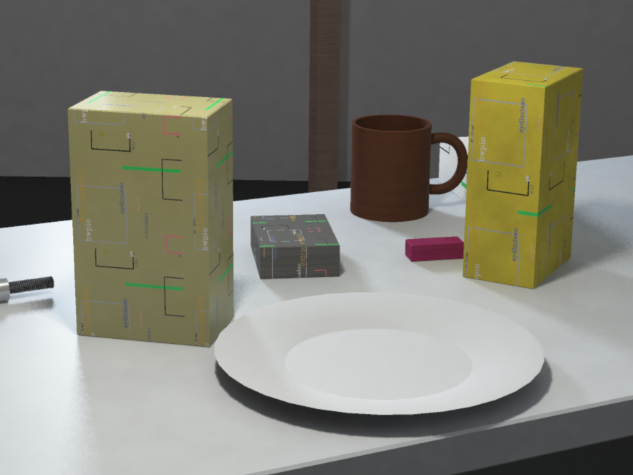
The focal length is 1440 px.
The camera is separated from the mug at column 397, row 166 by 51.6 in.
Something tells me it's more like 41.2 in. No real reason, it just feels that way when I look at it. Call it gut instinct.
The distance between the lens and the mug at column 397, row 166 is 51.6 in.
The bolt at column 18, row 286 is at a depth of 43.8 in.
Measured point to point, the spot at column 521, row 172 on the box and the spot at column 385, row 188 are 8.3 in apart.
